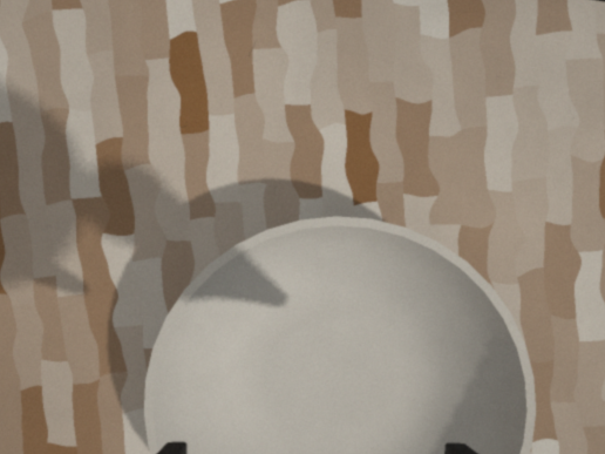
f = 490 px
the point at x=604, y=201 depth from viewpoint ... 192 mm
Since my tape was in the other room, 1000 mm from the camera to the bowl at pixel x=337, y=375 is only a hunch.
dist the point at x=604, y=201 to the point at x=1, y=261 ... 238 mm
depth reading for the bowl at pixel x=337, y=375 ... 191 mm
